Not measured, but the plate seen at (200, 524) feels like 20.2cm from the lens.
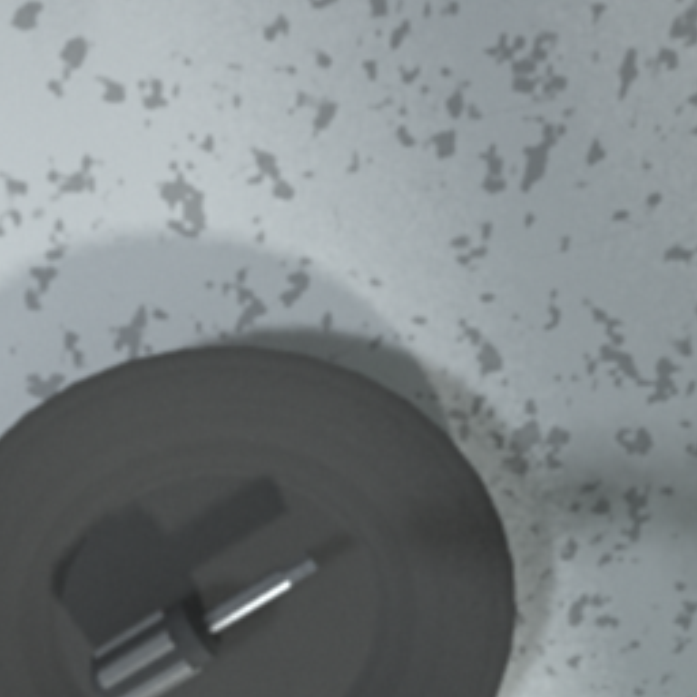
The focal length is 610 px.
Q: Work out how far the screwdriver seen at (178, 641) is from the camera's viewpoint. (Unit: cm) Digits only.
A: 15.9
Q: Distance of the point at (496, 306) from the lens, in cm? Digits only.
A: 20.5
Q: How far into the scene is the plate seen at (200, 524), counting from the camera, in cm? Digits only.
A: 17.9
